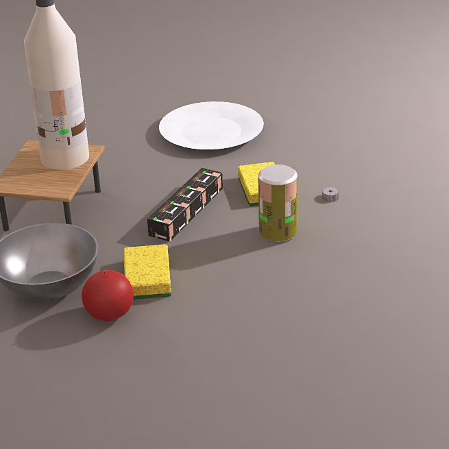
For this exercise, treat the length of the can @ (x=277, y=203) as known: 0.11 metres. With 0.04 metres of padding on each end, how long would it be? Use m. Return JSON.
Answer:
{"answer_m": 0.19}
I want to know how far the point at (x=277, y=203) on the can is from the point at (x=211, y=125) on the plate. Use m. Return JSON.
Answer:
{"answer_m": 0.38}
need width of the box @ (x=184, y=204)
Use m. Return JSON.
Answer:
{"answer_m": 0.04}
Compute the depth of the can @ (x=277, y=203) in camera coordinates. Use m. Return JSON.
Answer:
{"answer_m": 1.37}
